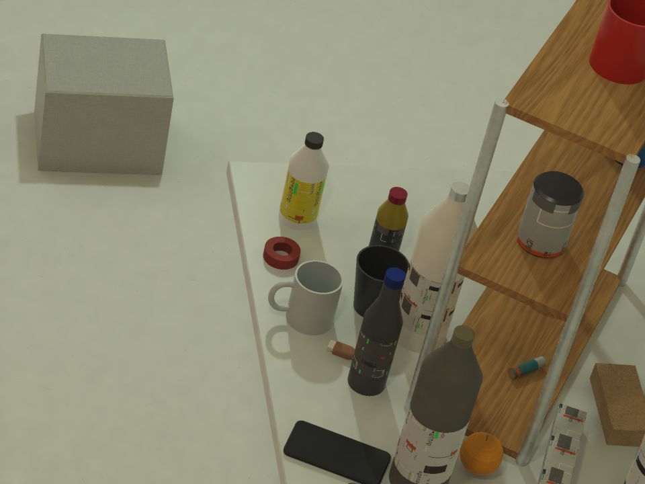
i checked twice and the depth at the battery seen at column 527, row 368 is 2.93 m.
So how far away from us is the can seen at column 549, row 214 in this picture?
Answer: 2.64 m.
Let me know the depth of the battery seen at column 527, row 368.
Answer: 2.93 m.
